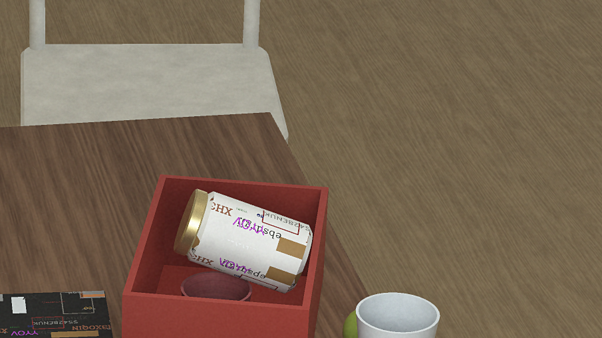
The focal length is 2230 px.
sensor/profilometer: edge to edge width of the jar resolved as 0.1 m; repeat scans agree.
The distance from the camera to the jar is 3.06 m.
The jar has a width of 0.1 m.
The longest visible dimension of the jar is 0.18 m.
